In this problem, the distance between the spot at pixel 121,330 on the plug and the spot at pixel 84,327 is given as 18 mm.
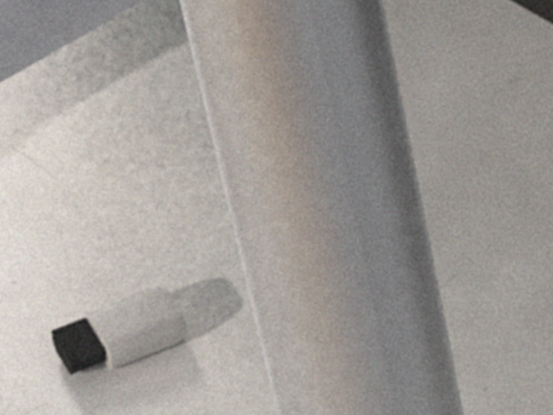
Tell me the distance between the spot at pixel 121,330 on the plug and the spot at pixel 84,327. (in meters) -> 0.018 meters
